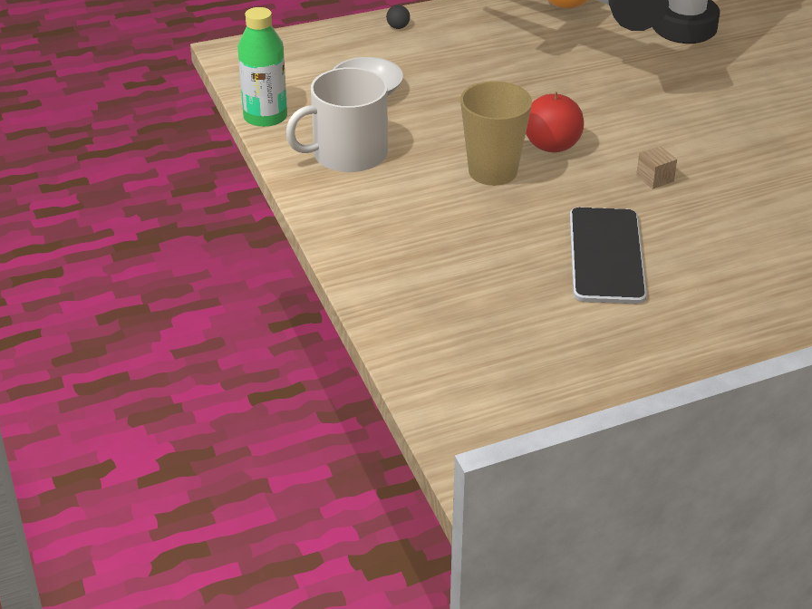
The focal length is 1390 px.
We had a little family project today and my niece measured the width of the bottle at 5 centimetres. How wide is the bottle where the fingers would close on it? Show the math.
Actual size ≈ 5.0 cm (from the question)
So the width is 5.0 cm.
